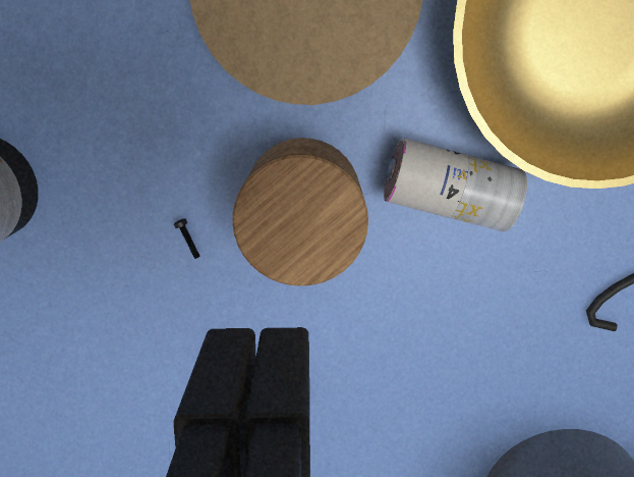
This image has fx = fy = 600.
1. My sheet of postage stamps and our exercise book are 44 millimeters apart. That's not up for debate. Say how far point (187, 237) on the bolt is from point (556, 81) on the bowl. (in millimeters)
163 millimeters.
